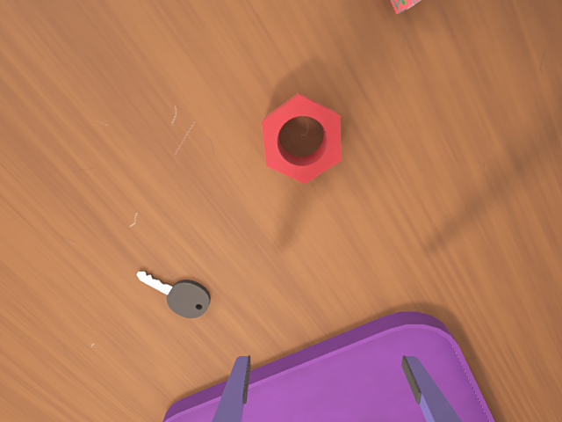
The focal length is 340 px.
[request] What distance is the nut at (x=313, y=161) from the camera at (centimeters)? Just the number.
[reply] 14.8
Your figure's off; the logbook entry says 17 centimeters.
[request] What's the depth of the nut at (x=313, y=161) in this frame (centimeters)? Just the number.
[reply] 17
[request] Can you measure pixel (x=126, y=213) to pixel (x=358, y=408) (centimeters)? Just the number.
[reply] 21.5
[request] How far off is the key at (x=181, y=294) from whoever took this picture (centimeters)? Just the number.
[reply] 21.8
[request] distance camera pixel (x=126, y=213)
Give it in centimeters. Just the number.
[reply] 20.1
